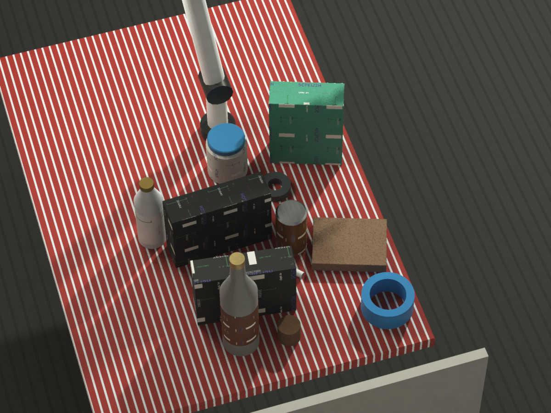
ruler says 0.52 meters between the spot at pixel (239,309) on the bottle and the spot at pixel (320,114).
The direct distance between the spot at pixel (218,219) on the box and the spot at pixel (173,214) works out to 0.1 meters.
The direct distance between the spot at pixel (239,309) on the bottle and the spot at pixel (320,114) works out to 0.52 meters.
